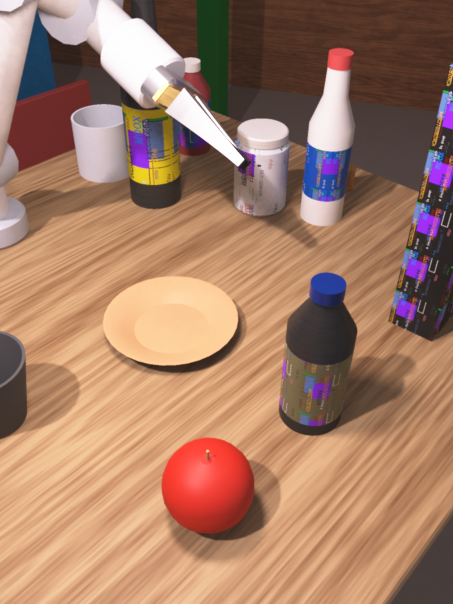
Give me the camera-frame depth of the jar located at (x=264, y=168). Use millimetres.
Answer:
about 852 mm
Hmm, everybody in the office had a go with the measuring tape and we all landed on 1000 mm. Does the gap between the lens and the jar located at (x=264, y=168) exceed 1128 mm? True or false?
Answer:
false
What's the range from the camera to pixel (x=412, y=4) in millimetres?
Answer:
about 3776 mm
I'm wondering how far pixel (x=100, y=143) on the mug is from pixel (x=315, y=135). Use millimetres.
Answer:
about 384 mm
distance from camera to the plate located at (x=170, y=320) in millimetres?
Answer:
about 853 mm
